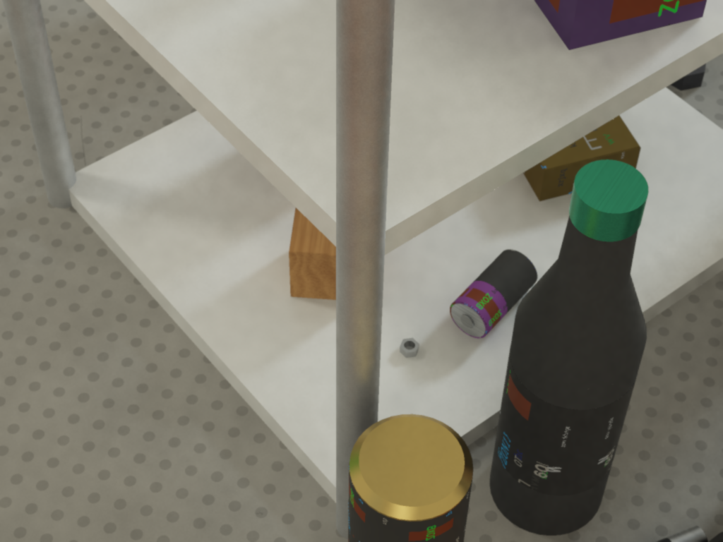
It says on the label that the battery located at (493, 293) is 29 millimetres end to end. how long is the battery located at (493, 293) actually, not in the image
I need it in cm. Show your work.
Real span = 2.9 cm (given)
There's nothing to calculate: the length is 2.9 cm.
